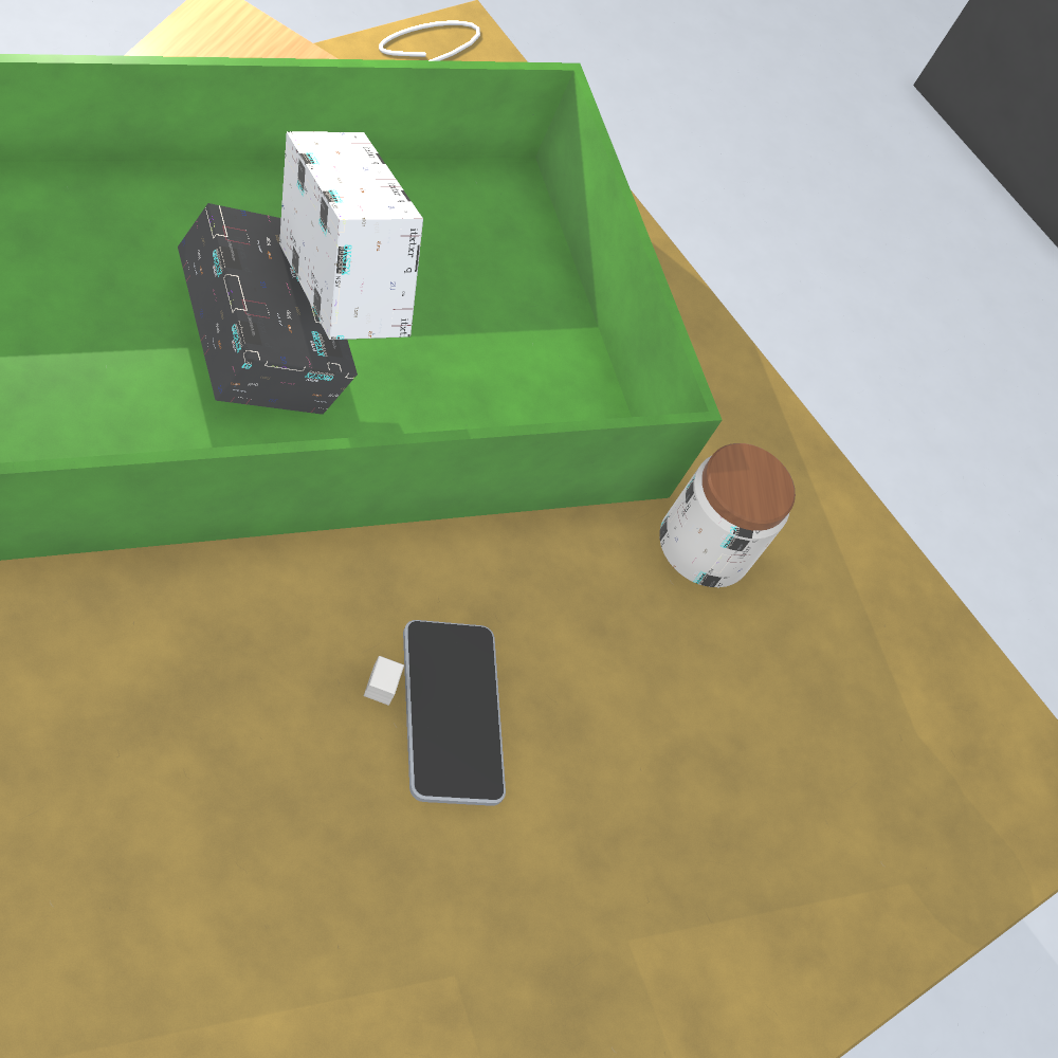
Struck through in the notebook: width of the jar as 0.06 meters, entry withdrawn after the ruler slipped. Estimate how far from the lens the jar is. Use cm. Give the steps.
Real size ≈ 8.2 cm
Opposite edges: (685, 486), (768, 543)
Size in pixels = √((768 − 685)² + (543 − 486)²) = 101 px
Focal length ≈ 1800 px
Depth = focal length × real size ÷ size in pixels = 1800 × 8.2 ÷ 101 = 146.1 cm
